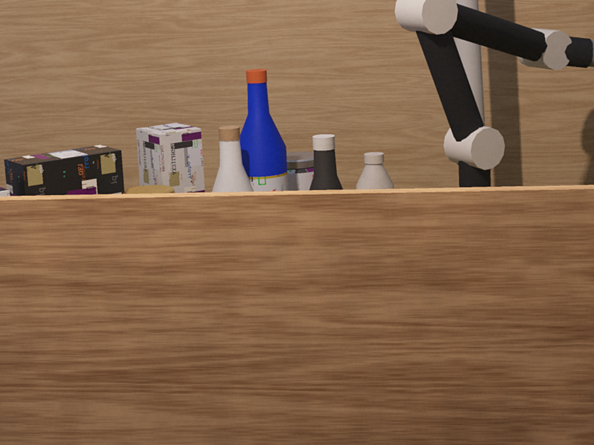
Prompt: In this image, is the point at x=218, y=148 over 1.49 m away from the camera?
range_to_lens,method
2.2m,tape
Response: Yes

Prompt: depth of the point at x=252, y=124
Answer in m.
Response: 1.79 m

